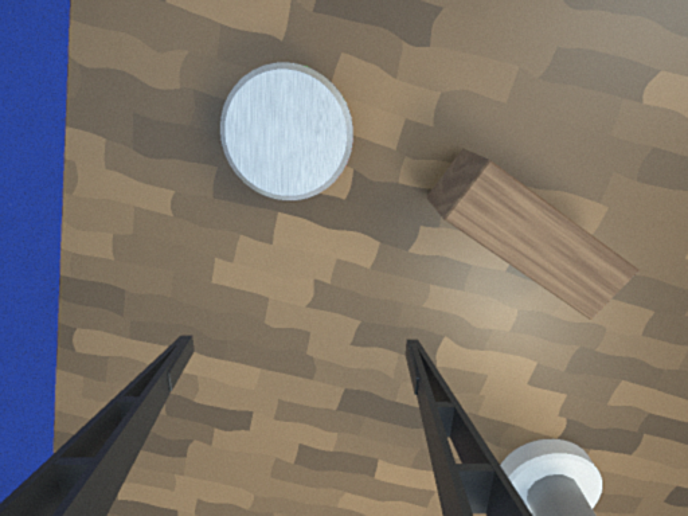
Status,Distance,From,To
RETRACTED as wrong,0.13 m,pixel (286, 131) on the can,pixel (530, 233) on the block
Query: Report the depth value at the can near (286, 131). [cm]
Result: 27.1
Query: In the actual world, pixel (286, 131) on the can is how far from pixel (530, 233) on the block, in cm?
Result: 16.3
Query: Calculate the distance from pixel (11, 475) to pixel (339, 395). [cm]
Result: 190
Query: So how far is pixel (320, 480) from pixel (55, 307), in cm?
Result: 132.2
